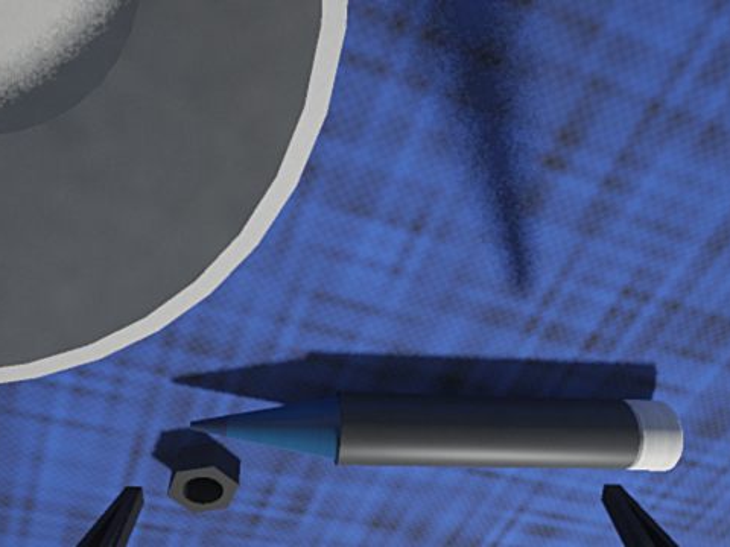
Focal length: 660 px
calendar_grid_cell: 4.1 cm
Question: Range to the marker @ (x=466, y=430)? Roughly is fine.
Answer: 15 cm

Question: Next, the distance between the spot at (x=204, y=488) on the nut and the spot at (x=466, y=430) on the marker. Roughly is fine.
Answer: 7 cm

